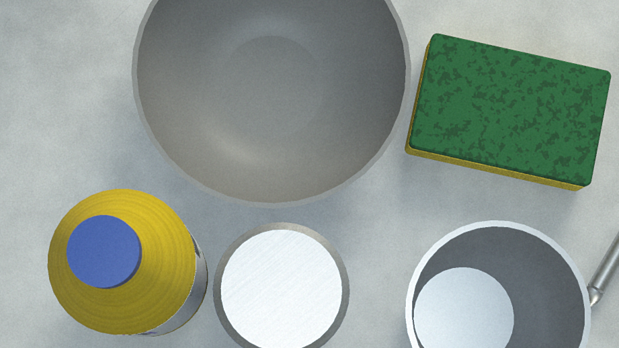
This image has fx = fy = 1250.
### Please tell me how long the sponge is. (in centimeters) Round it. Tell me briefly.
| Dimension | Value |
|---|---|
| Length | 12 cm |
Using the given value, 12 cm.

